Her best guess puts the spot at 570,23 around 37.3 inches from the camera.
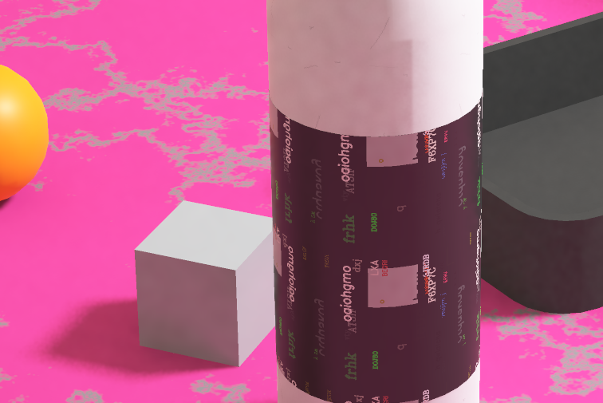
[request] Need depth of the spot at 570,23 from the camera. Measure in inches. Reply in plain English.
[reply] The depth of the spot at 570,23 is 51.3 inches.
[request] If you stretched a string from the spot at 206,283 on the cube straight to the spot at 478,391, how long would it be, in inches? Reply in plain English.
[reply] Straight-line distance, the spot at 206,283 on the cube to the spot at 478,391: 4.9 inches.
